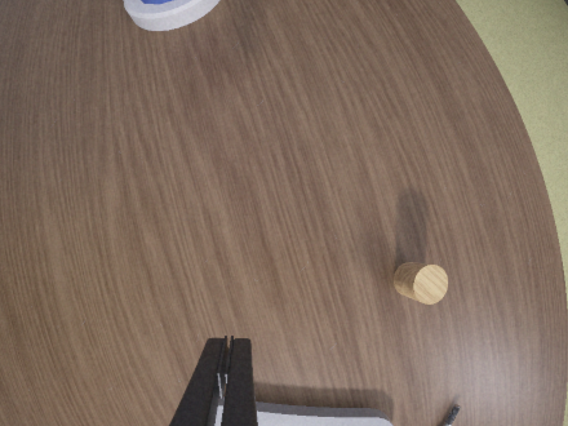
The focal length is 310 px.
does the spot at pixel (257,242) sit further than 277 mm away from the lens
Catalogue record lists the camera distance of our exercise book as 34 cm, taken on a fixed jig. no
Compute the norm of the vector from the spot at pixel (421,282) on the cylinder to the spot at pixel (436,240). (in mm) 49 mm
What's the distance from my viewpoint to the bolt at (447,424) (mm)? 165 mm
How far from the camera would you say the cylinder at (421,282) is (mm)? 152 mm
